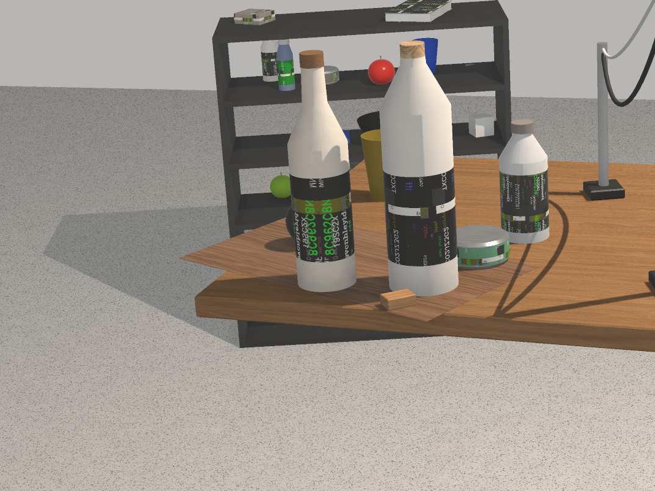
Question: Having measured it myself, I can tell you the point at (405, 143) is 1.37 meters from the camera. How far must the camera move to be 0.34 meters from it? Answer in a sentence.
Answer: It works out to 1.03 meters.

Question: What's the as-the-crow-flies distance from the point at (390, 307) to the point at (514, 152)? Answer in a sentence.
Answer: A straight line from the point at (390, 307) to the point at (514, 152) would be 0.23 meters long.

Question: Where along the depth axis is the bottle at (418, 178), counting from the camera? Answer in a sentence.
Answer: The distance from the camera to the bottle at (418, 178) is 1.38 meters.

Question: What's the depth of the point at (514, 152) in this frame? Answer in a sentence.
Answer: The point at (514, 152) sits 1.51 meters from the camera.

